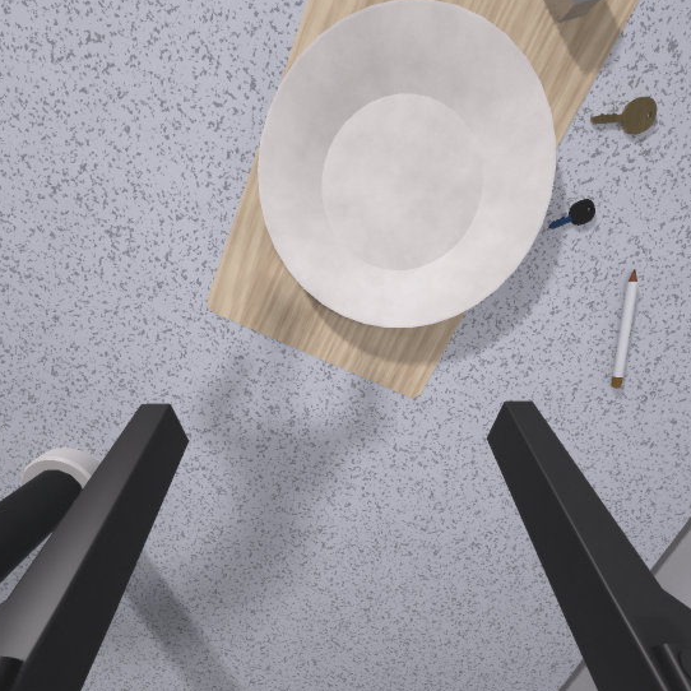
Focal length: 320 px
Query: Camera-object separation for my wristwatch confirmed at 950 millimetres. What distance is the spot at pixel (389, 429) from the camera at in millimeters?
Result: About 367 millimetres from the camera.
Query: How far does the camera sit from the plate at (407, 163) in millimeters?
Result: The plate at (407, 163) sits about 295 millimetres away.
